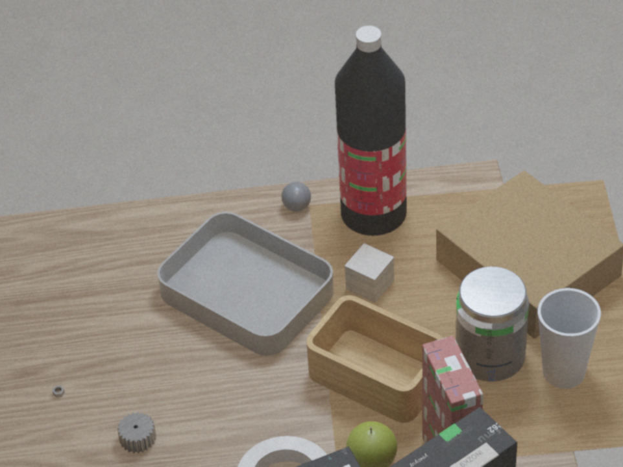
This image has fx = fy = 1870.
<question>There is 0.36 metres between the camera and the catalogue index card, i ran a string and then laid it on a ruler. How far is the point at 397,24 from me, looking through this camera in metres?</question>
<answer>3.83 metres</answer>
